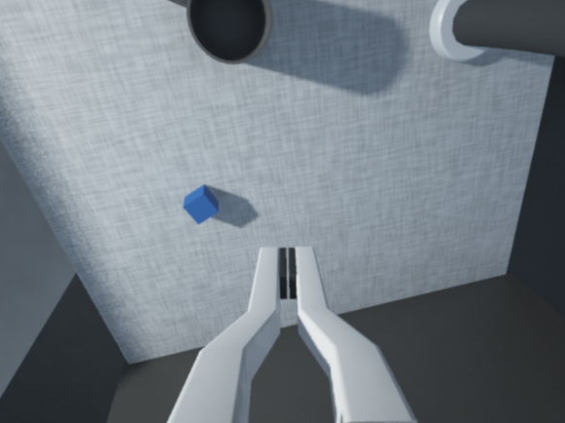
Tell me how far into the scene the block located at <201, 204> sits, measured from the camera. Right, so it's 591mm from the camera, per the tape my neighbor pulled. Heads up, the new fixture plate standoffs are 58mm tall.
591mm.

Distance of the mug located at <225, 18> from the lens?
About 506mm.

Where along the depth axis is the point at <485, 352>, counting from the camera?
About 682mm.

